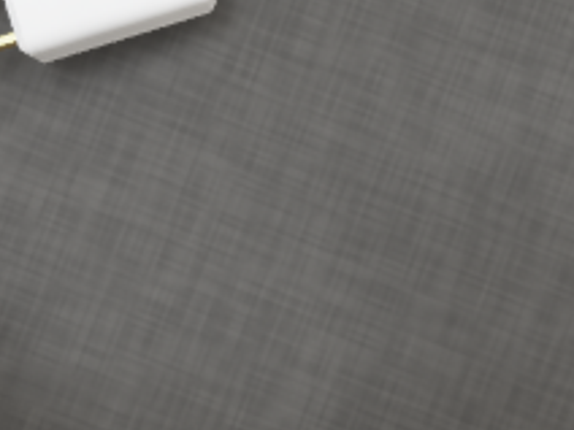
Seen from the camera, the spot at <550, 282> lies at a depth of 22 cm.
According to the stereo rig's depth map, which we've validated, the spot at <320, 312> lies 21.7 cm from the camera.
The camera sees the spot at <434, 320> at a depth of 21.8 cm.
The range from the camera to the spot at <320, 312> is 21.7 cm.
